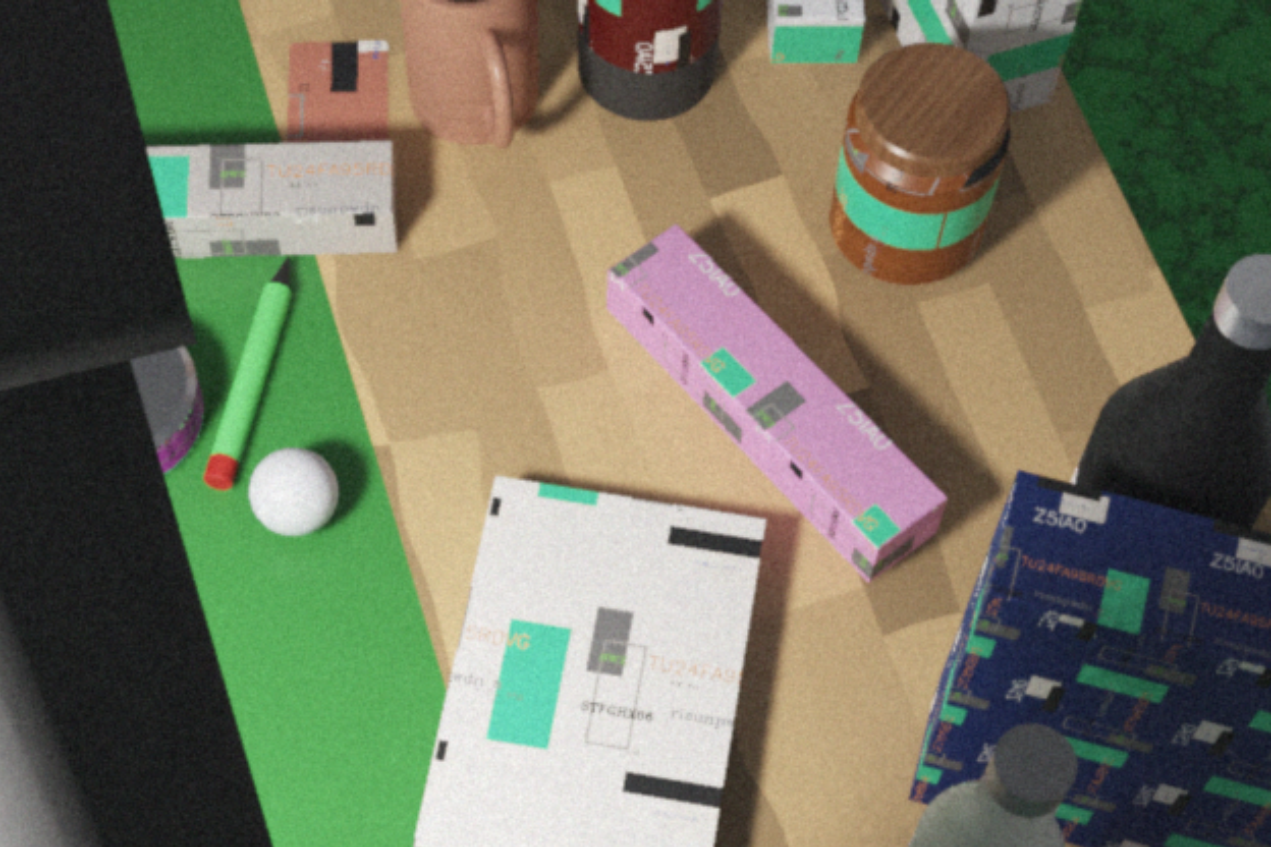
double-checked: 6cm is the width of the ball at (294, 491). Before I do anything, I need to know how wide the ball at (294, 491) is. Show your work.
Physical size ≈ 6.0 cm (your figure)
There's nothing to calculate: the width is 6.0 cm.
